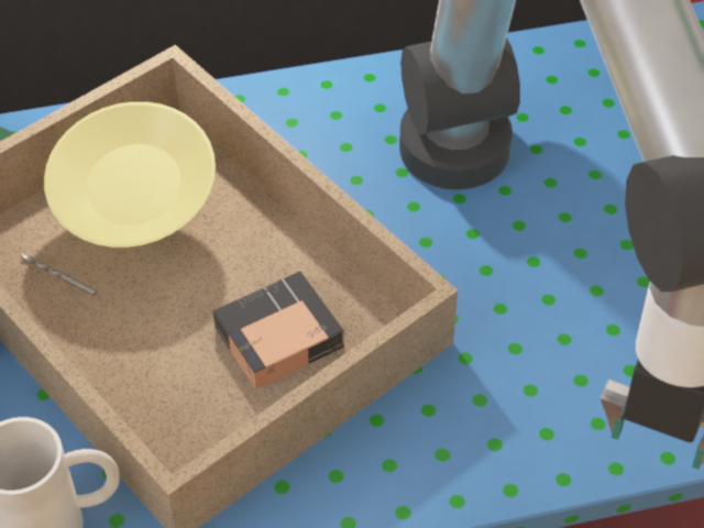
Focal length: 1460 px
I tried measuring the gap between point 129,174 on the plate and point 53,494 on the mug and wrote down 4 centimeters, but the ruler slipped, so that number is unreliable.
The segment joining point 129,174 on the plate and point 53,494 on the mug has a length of 35 centimeters.
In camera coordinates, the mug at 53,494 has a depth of 109 centimeters.
